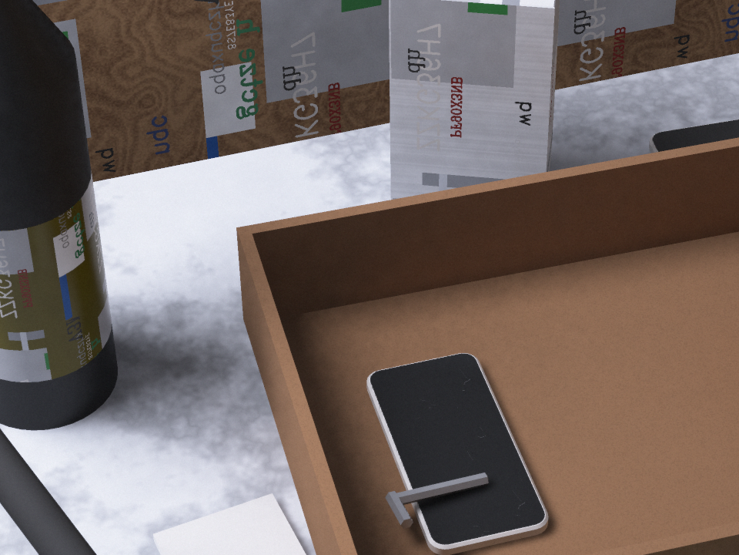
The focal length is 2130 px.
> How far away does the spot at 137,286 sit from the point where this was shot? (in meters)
1.335 meters.
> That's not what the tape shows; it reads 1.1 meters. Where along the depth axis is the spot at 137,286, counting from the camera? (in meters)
1.1 meters.
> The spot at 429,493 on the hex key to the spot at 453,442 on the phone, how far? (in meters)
0.041 meters.
